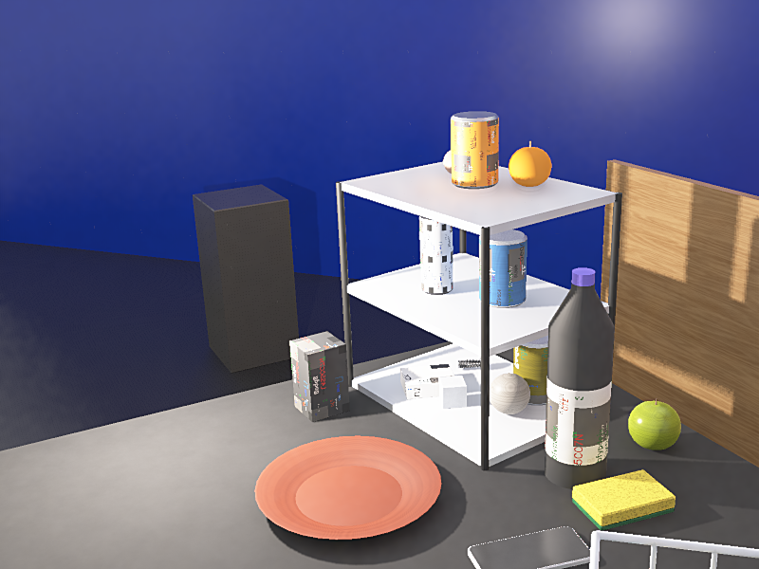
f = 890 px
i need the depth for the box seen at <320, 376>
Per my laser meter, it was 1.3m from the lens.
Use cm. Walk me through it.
Distance = 130.0 cm, as given
So the depth is 130.0 cm.
